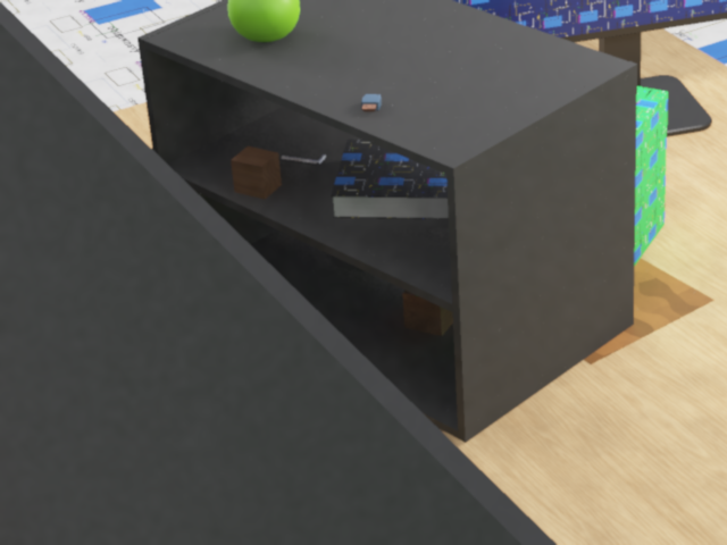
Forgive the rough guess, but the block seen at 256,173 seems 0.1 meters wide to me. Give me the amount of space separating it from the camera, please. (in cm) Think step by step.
True span ≈ 5.4 cm
Edges: (233, 174), (279, 170)
Apparent span = √((279 - 233)² + (174 - 170)²) = 46 px
Focal length ≈ 1930 px
Depth = focal length × true span / apparent span = 1930 × 5.4 / 46 = 226.6 cm
